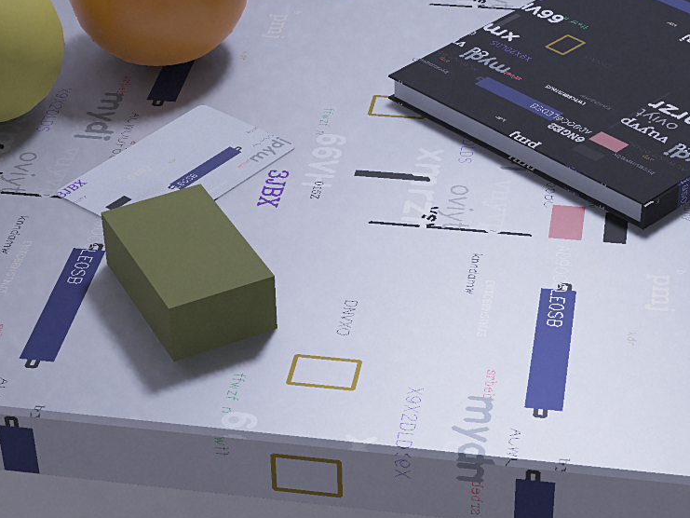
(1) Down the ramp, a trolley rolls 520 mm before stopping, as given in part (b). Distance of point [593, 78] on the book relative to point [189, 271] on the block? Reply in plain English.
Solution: Roughly 217 mm.
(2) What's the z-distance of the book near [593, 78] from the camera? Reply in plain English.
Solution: Close to 774 mm.
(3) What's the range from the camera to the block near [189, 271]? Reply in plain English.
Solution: About 649 mm from the camera.
